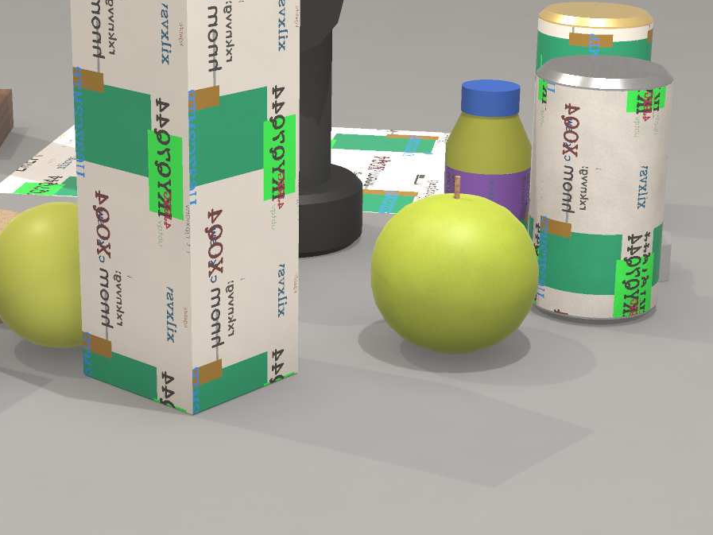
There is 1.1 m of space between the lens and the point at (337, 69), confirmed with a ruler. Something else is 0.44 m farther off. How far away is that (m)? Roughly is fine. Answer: 1.54
